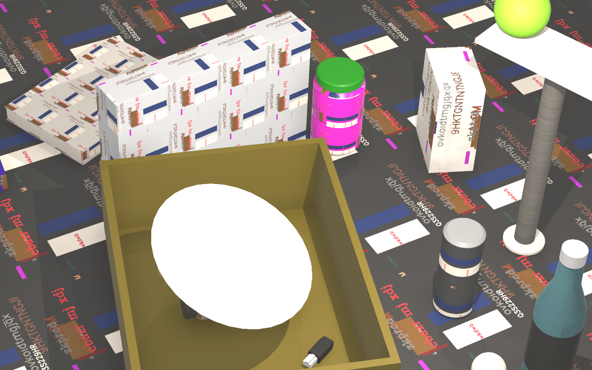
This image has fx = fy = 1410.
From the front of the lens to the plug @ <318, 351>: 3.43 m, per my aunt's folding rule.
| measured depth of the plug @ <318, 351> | 3.43 m |
